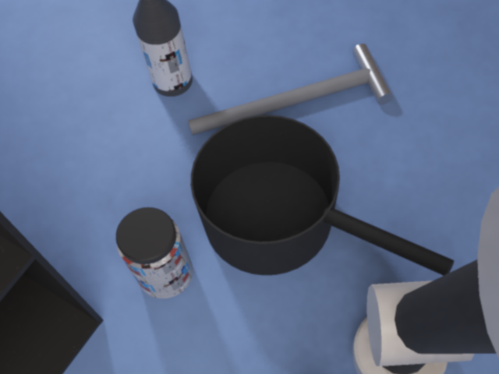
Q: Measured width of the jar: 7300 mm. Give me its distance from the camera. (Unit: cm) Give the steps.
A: 7300 mm can't be right, so I'll go by the picture.
Actual span ~ 7.7 cm
Endpoints: (130, 269), (181, 235)
Span in the image = sqrt((181 - 130)**2 + (269 - 235)**2) = 61 px
Focal length ~ 590 px
Distance = focal length * actual span / span in the image = 590 * 7.7 / 61 = 74.5 cm
